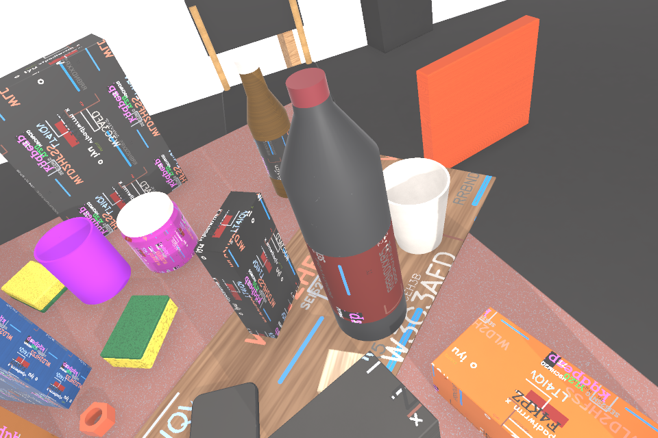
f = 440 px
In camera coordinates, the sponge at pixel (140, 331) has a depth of 56 cm.
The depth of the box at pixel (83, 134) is 67 cm.
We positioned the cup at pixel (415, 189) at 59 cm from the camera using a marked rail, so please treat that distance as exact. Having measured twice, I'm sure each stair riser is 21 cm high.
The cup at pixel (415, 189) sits 59 cm from the camera.
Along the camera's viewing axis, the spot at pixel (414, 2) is 275 cm out.
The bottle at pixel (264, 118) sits 62 cm from the camera.
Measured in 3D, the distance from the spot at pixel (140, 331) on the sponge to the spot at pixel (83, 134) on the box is 32 cm.
